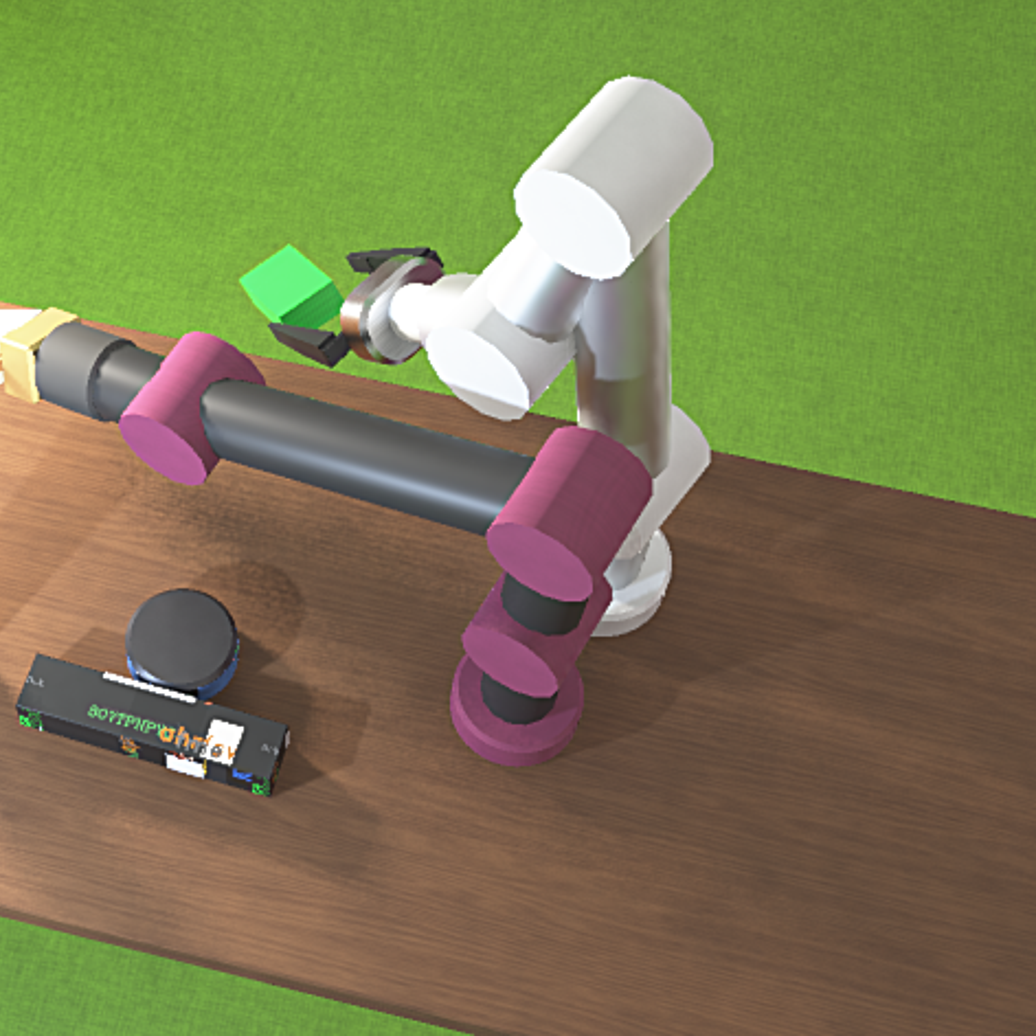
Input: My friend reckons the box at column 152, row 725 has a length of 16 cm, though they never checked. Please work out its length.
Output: 20 cm end to end.
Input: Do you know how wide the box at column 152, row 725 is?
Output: Probably around 5 cm.
